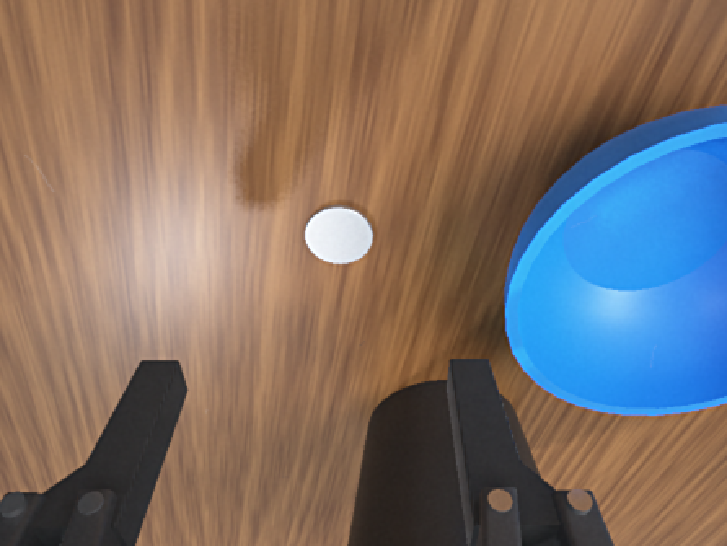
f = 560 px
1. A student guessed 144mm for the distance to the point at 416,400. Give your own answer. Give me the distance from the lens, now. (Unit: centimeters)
20 cm
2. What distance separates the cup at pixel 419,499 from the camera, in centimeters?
16.5 cm
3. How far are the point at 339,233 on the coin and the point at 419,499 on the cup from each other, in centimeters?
8.1 cm
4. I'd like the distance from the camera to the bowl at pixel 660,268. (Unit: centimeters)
16.6 cm
